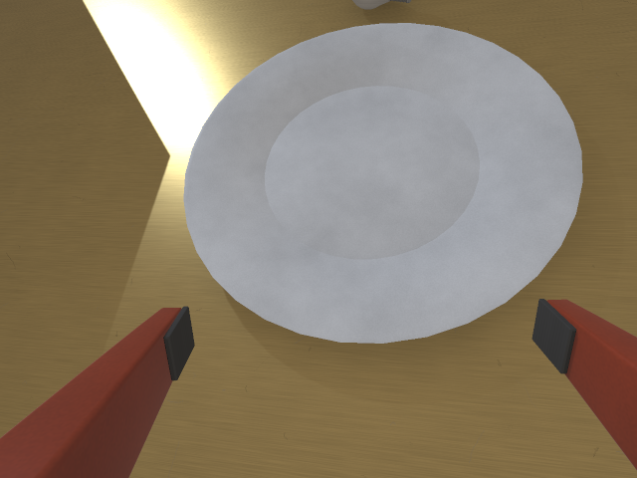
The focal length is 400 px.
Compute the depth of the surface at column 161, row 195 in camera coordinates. 29.9 centimetres
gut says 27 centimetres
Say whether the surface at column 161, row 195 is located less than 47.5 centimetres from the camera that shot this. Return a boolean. true
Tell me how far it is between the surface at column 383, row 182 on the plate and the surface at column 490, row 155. 6.9 centimetres
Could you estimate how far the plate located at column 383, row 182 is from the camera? 26.4 centimetres
